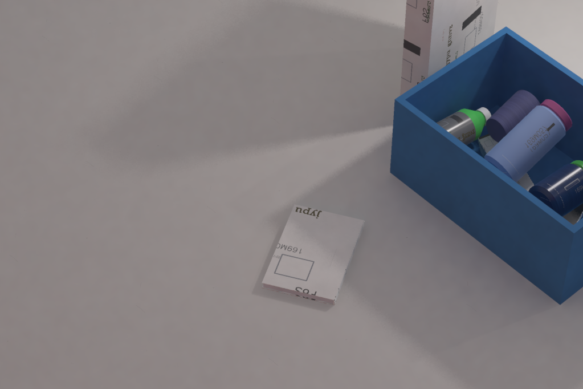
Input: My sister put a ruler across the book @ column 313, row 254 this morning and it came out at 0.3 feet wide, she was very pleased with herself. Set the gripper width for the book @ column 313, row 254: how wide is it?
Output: 0.3 feet.
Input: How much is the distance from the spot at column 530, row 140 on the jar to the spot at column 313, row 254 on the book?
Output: 1 foot.
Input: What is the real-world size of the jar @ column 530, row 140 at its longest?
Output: 0.4 feet.
